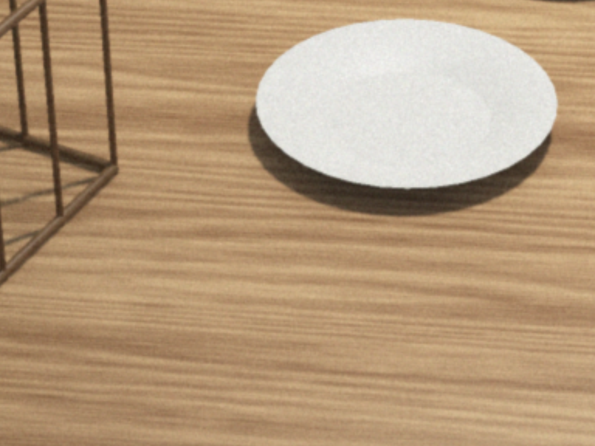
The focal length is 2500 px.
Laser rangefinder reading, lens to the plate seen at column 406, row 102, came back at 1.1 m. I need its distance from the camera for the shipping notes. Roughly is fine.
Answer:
1.1 m
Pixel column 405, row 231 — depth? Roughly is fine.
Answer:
~1 m
